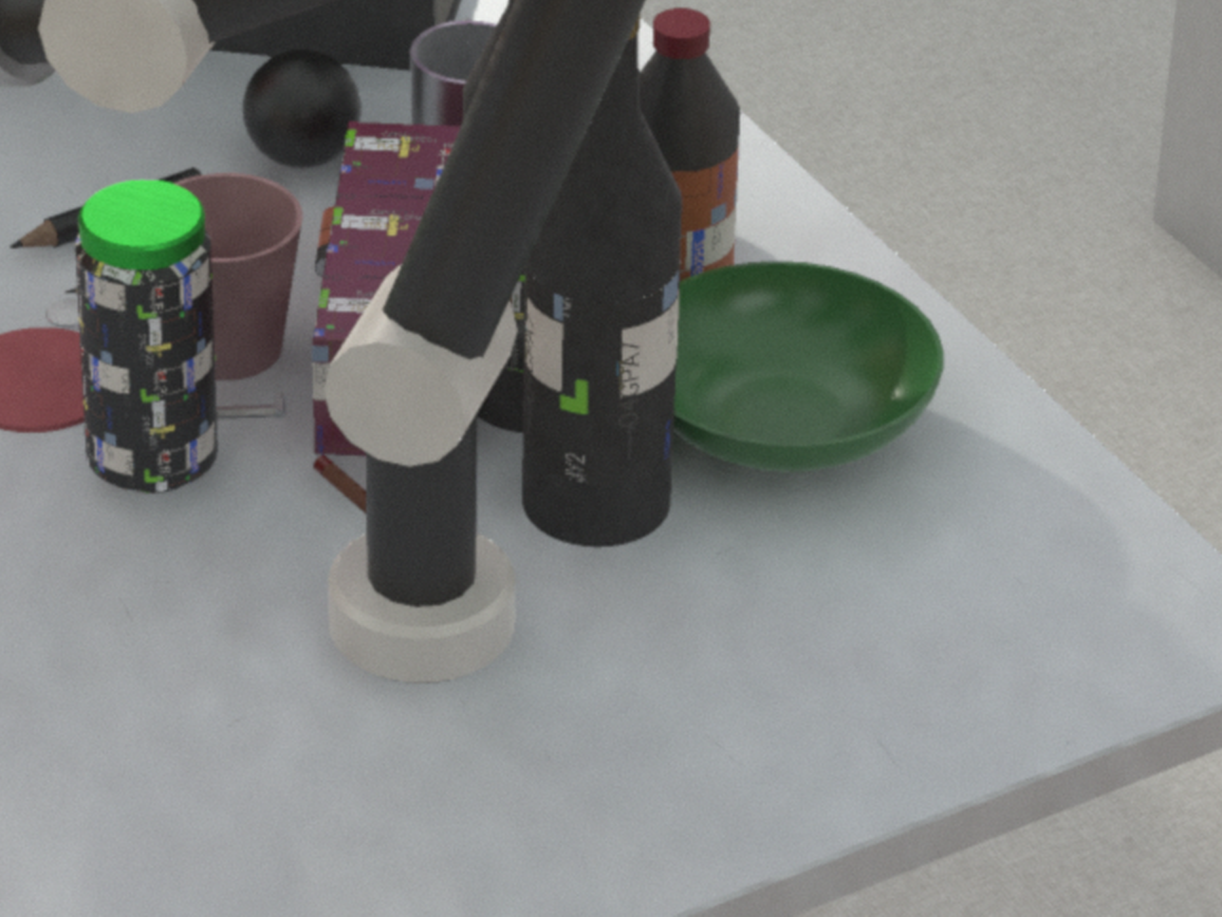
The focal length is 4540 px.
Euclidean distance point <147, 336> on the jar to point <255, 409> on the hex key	0.13 m
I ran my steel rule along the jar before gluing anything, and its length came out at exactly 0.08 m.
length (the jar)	0.08 m
